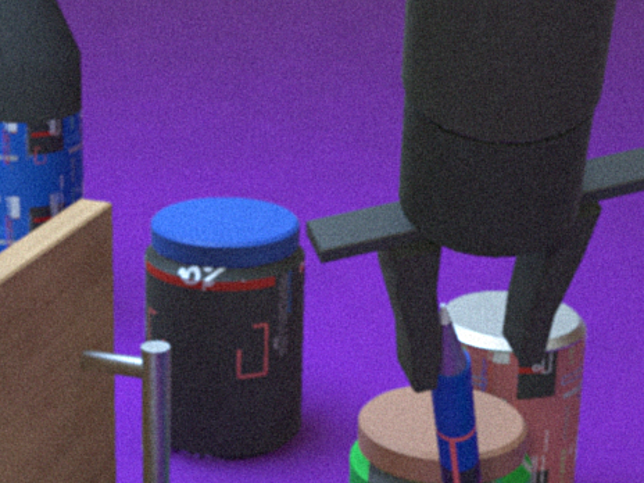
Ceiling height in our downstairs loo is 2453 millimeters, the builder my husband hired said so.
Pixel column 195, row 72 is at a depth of 1759 millimeters.
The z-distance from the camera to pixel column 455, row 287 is 1144 millimeters.
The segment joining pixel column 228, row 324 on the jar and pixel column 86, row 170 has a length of 582 millimeters.
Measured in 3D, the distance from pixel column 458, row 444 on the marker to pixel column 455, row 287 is 582 millimeters.
